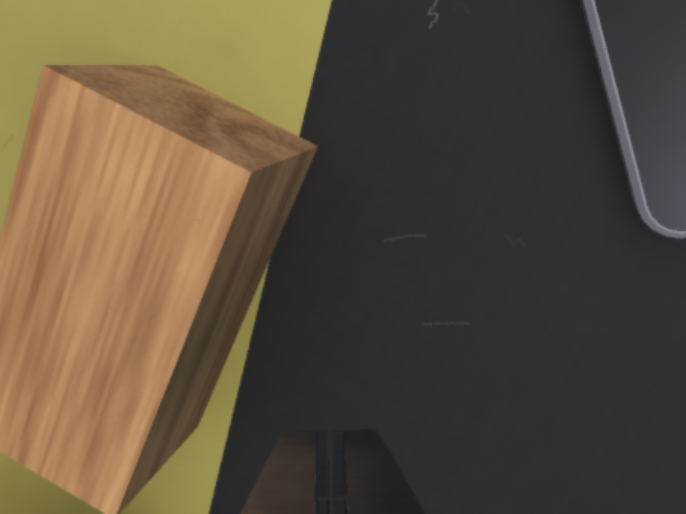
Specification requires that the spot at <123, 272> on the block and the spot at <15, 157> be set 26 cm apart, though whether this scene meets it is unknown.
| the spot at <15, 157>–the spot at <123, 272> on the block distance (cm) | 8 |
